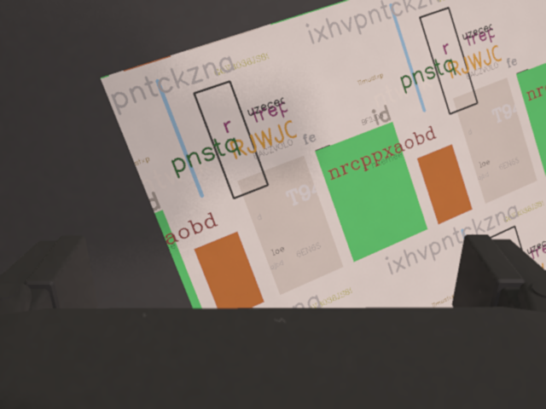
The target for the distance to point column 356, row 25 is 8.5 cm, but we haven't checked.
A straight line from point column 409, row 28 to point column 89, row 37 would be 11.4 cm long.
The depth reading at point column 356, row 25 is 18.3 cm.
